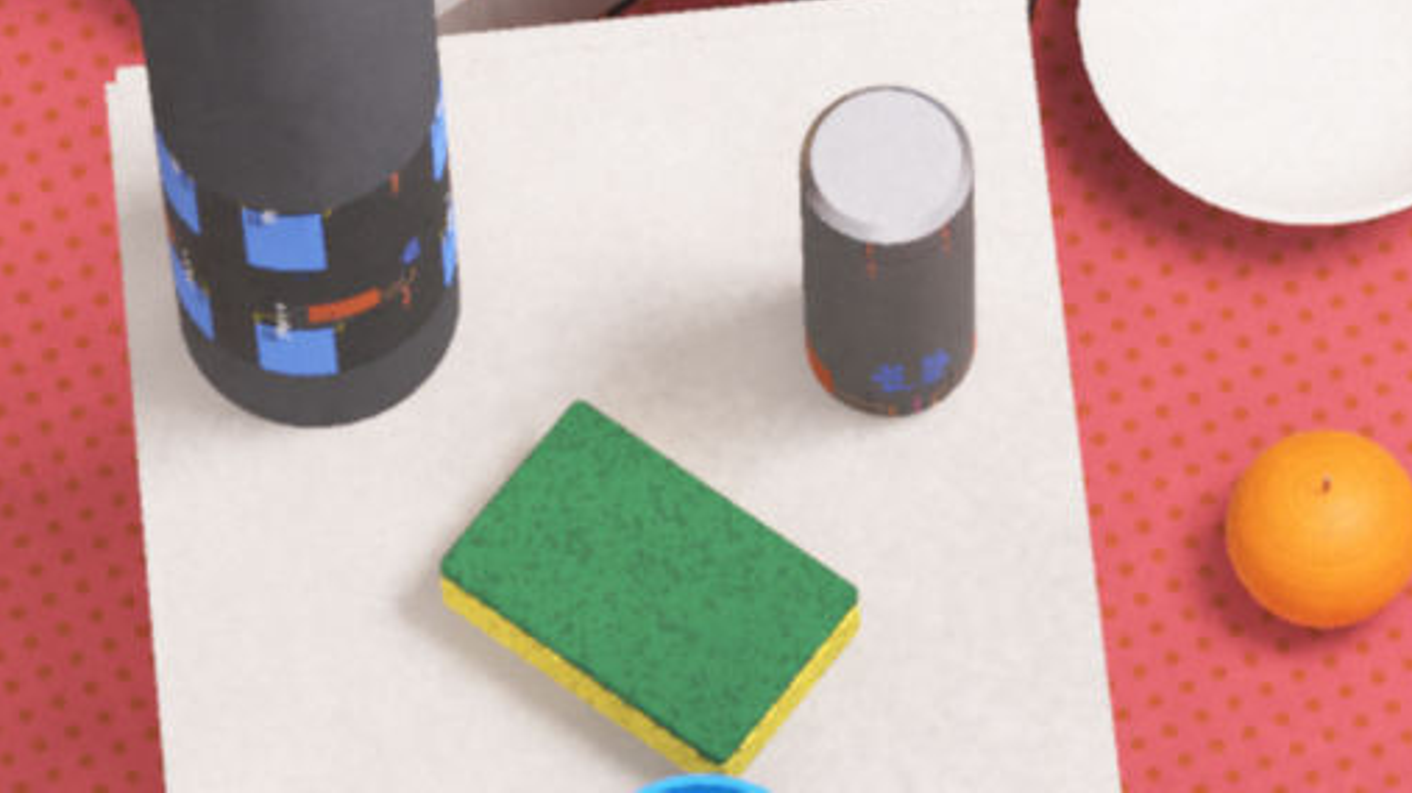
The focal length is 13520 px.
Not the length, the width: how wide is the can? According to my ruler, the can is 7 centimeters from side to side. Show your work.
Actual size = 7.0 cm (your figure)
No estimate is needed, so the answer is 7.0 cm.
